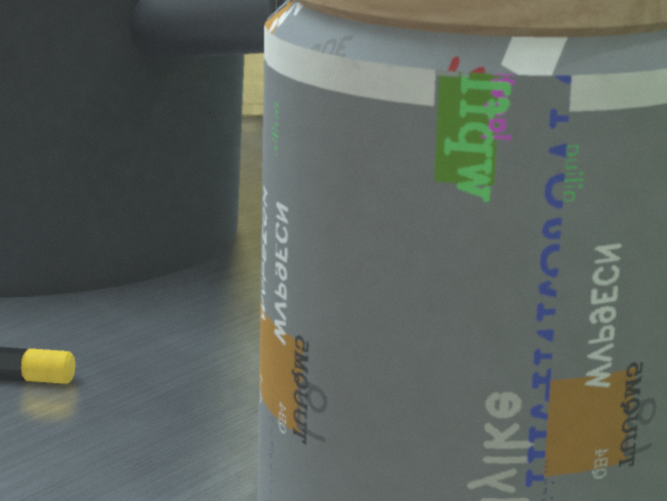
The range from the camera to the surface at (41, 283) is 0.528 m.
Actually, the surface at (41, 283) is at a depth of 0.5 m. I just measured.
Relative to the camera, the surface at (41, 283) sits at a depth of 0.5 m.
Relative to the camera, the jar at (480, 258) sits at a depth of 0.26 m.
